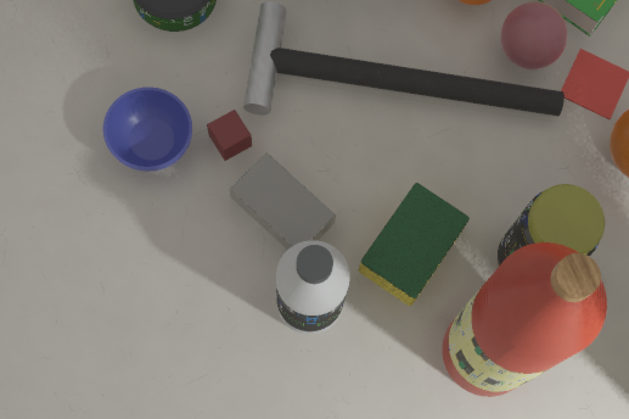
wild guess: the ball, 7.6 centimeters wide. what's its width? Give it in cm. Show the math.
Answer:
Distance from the camera ≈ 100.6 cm
Edge pixels: (500, 35), (566, 35)
Size in the image = 566 - 500 = 66 px
Focal length ≈ 1020 px
True size = distance from the camera · size in the image / focal length = 100.6 · 66 / 1020 = 6.5 cm
